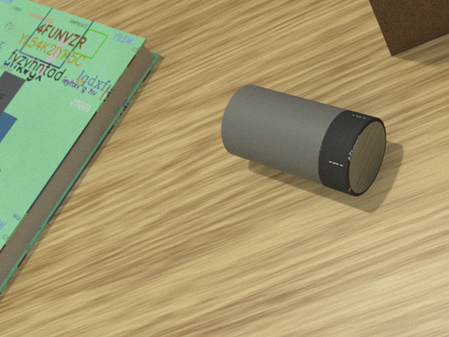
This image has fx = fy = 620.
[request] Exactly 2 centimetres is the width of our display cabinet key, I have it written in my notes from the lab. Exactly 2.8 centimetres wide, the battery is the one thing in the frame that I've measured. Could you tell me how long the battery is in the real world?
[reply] 6.2 centimetres.
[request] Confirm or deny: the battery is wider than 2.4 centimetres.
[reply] yep
